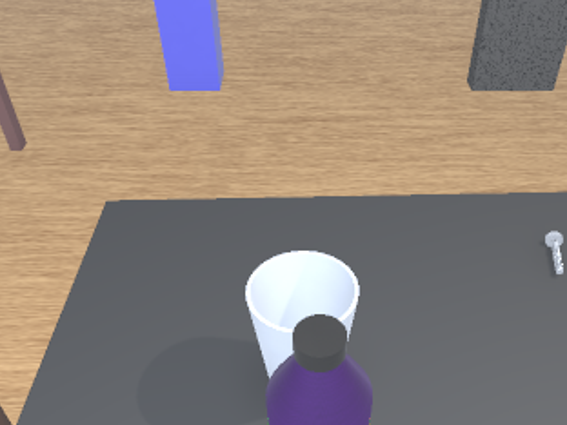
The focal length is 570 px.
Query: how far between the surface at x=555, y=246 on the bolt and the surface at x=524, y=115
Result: About 201.7 cm apart.
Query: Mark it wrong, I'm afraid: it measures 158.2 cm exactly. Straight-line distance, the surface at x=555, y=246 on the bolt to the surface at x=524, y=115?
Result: It comes to 158.2 cm.
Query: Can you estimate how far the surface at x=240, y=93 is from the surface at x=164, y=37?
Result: I get 30.6 cm.
